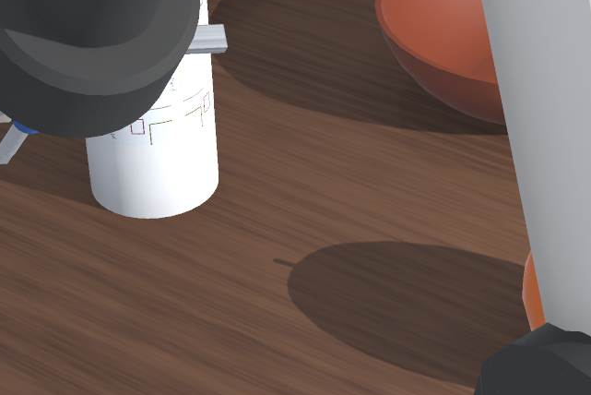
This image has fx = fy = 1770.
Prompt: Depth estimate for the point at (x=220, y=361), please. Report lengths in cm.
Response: 72 centimetres

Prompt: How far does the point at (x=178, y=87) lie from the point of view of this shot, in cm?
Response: 77 centimetres

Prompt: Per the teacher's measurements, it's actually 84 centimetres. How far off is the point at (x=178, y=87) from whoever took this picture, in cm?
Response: 84 centimetres

